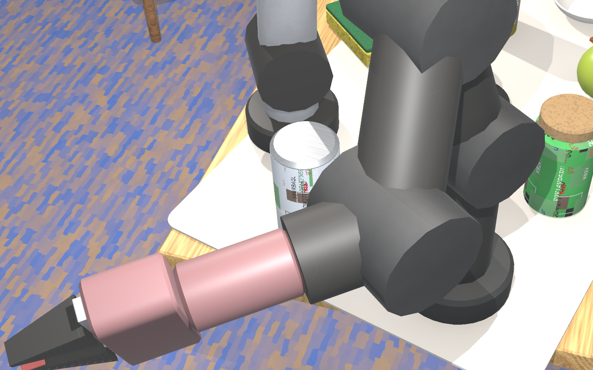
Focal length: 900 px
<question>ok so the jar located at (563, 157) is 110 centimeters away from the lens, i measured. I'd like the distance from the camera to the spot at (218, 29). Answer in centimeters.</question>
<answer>306.5</answer>
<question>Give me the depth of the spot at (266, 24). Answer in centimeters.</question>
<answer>117.3</answer>
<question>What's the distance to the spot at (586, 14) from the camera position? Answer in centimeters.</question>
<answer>149</answer>
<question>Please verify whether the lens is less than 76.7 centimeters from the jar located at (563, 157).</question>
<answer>no</answer>
